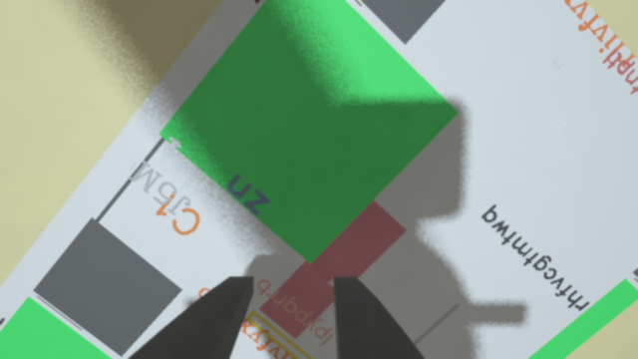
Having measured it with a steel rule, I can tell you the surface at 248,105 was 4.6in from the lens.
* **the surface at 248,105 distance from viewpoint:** 4.6in
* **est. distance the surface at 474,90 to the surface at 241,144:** 3.2in
